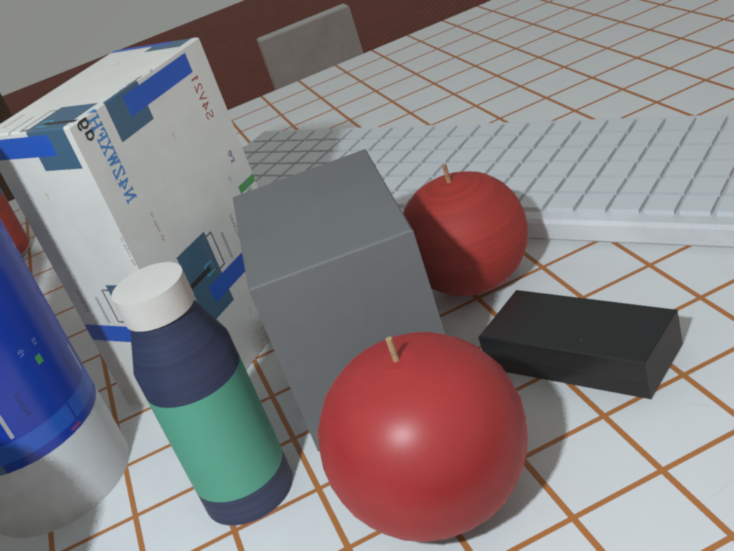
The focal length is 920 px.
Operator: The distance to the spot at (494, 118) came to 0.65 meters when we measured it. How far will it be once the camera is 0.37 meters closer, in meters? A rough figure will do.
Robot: 0.28
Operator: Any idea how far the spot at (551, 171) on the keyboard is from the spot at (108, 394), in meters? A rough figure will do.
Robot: 0.27
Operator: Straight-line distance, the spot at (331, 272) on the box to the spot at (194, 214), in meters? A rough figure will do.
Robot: 0.11
